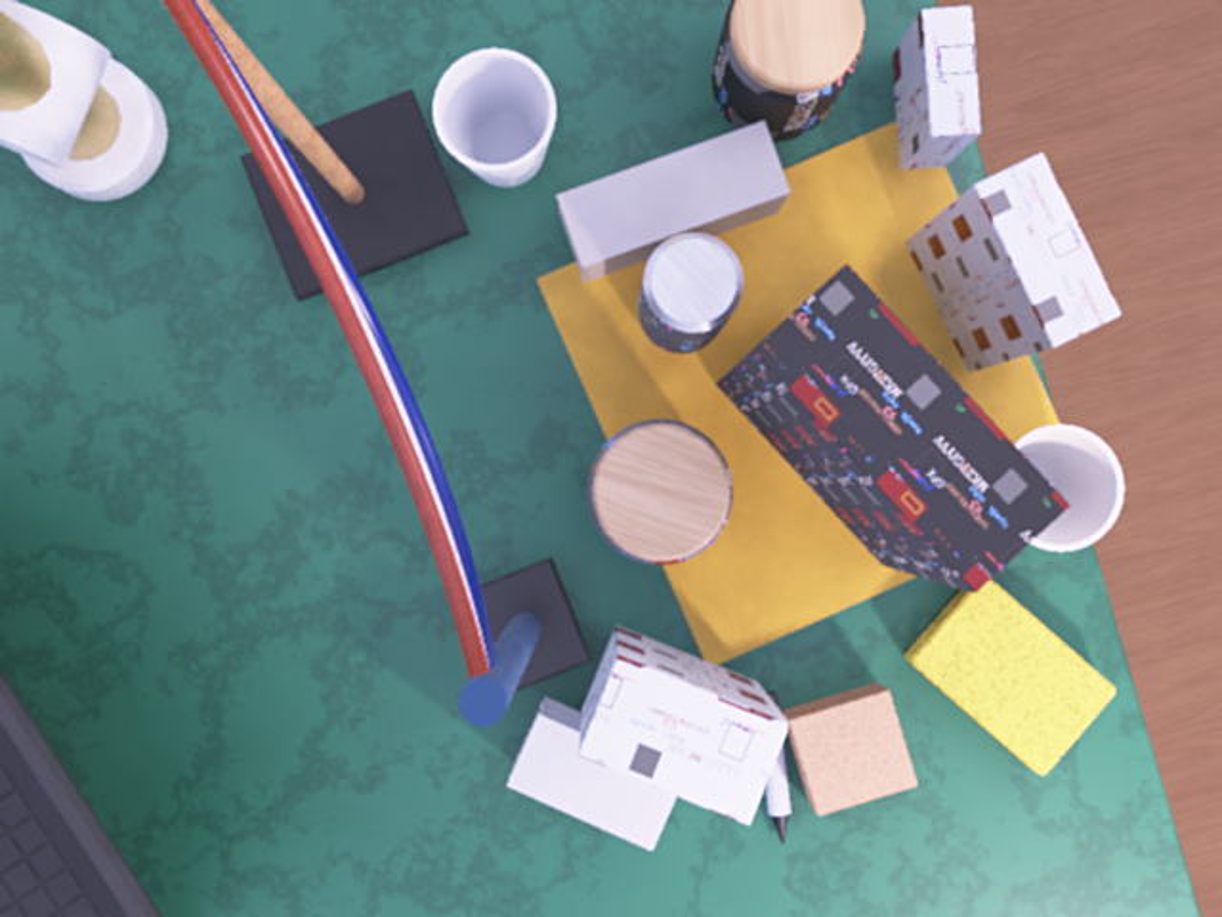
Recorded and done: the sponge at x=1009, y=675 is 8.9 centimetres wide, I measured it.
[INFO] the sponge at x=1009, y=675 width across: 8.9 centimetres.
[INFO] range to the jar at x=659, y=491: 97.6 centimetres.
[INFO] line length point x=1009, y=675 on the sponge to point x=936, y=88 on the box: 44.8 centimetres.
